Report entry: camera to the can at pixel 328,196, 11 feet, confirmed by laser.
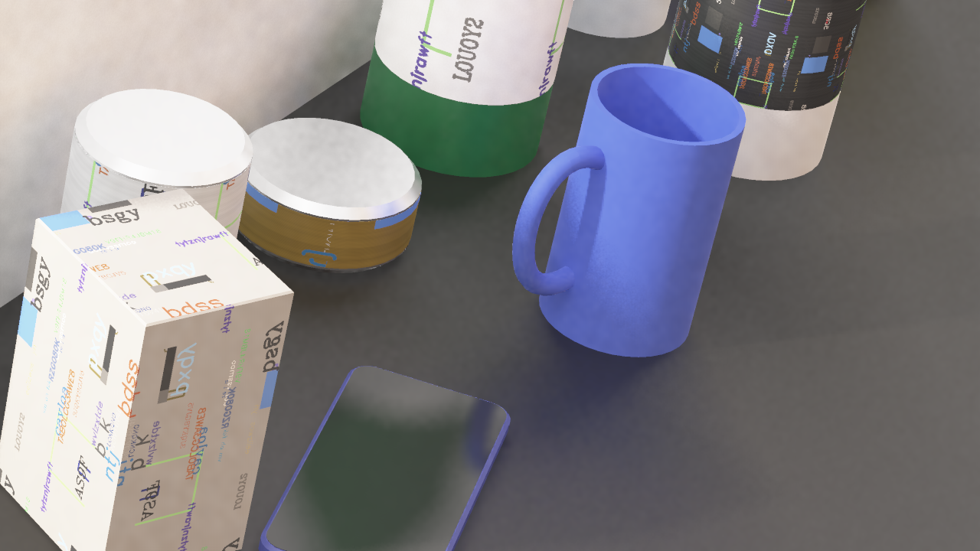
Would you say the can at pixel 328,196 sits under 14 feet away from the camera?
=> yes
